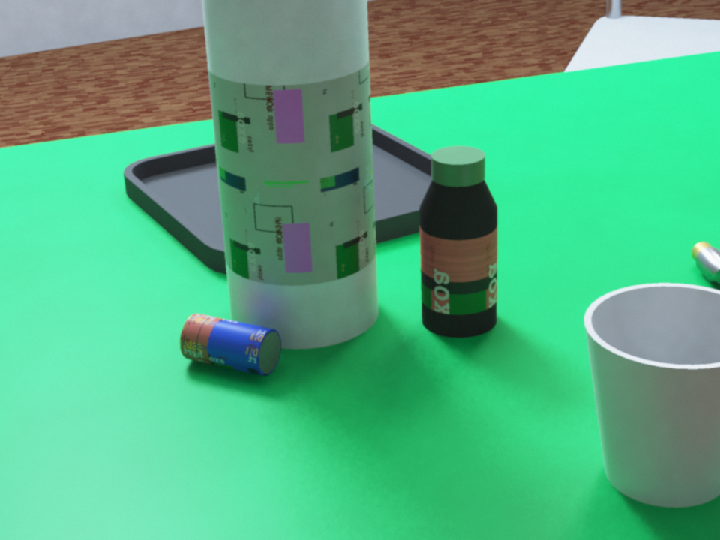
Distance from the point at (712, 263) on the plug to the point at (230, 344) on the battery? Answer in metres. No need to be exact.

0.3

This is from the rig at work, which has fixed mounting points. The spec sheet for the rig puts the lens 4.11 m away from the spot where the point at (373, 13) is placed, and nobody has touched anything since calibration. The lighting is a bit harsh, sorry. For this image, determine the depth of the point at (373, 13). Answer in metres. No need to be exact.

4.11

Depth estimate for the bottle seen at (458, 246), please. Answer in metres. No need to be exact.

0.68

